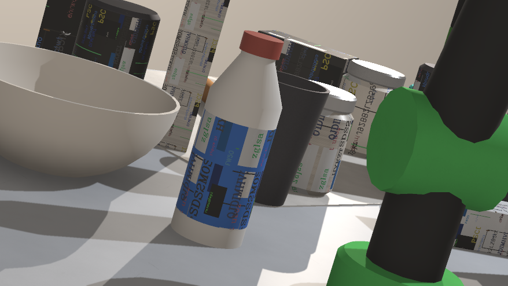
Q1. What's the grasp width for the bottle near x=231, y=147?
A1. 5 centimeters.

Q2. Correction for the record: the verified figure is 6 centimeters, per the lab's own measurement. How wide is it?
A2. 6 centimeters.

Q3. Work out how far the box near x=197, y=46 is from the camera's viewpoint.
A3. 121 centimeters.

